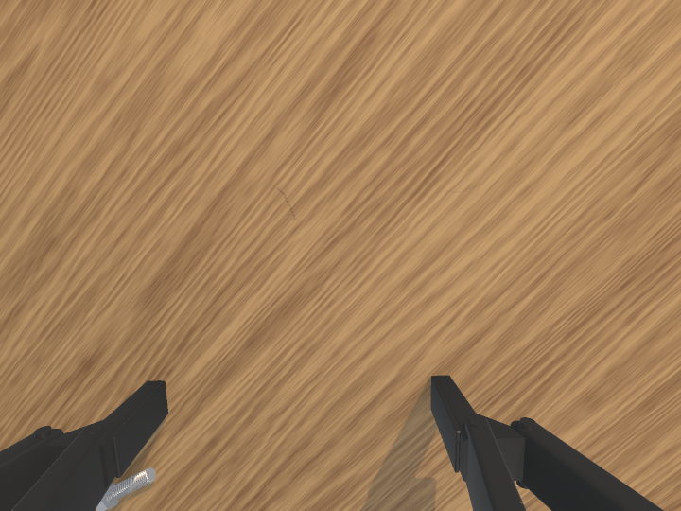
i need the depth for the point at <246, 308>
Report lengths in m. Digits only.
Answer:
0.16
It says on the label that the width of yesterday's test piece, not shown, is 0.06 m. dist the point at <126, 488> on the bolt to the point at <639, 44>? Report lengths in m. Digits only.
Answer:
0.25
